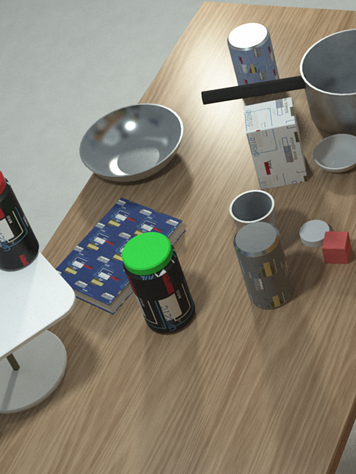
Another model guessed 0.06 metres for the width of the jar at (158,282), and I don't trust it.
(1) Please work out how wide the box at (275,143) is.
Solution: ~0.08 metres
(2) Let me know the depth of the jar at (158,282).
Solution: ~1.49 metres
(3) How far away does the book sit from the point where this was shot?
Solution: ~1.69 metres
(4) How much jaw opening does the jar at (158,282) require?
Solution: ~0.07 metres
